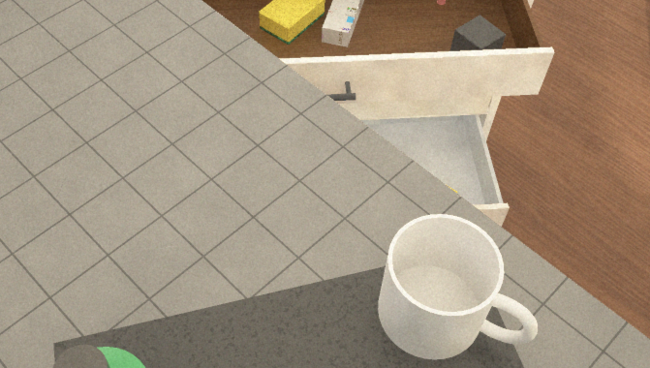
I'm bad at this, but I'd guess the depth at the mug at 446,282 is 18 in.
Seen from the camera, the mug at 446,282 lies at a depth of 23.9 in.
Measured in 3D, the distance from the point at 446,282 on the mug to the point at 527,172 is 42.2 in.
